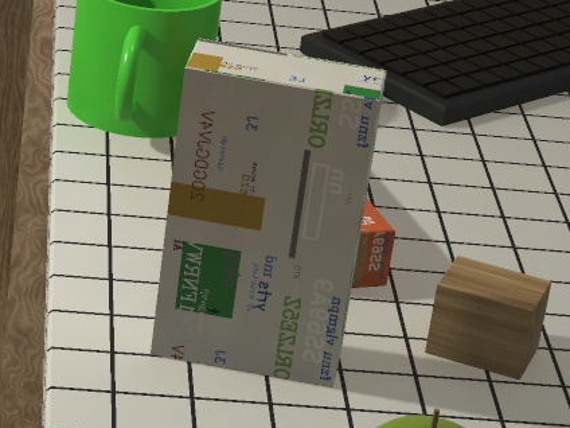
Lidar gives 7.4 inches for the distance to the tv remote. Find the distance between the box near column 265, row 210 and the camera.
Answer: ~44 inches.
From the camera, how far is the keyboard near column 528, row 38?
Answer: ~61.8 inches.
